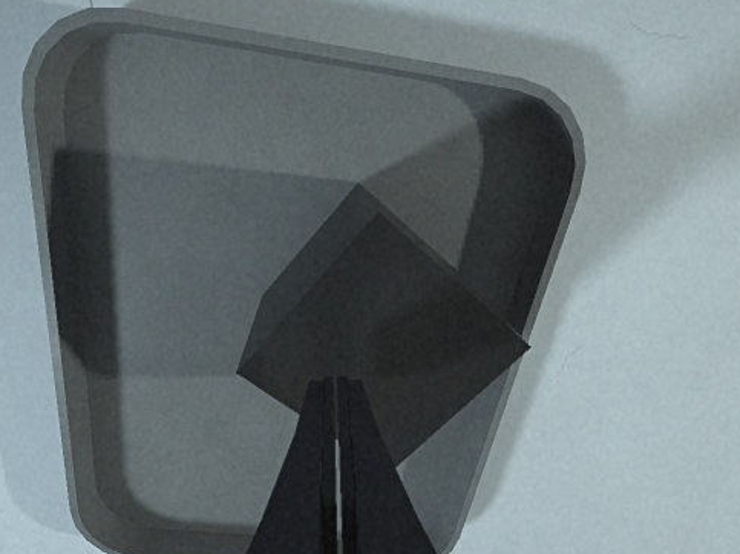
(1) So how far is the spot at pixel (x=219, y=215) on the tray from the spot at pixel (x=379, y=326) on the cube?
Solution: Approximately 0.068 metres
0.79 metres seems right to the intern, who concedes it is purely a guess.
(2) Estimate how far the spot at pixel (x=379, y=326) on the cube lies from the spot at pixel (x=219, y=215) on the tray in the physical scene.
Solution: Approximately 0.068 metres
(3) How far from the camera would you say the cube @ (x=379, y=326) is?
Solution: Approximately 0.095 metres
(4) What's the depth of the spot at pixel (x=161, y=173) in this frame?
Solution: Approximately 0.125 metres
